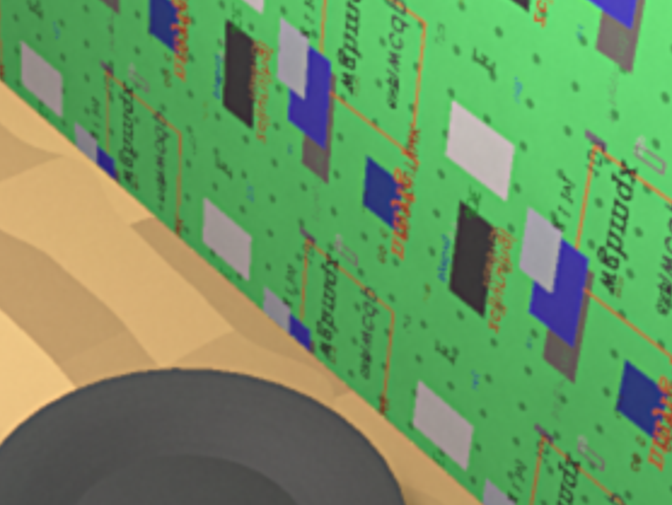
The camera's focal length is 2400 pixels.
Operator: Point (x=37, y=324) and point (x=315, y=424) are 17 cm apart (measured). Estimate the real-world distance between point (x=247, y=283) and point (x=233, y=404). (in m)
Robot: 0.71
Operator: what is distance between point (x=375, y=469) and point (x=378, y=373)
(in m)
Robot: 0.64
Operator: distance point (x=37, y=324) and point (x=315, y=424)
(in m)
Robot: 0.17
